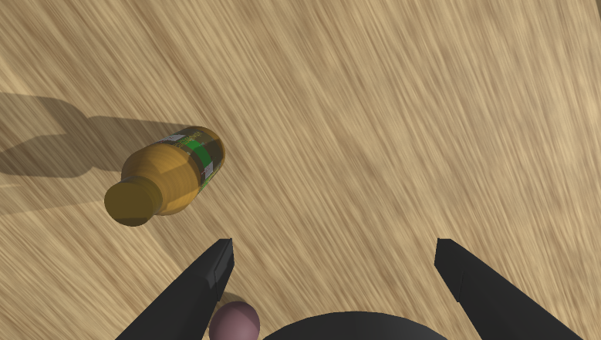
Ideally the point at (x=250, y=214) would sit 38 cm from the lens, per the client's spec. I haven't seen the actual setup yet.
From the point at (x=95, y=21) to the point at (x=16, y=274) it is 30.9 cm.
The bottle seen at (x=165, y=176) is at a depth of 20.8 cm.
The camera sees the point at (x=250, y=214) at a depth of 33.4 cm.
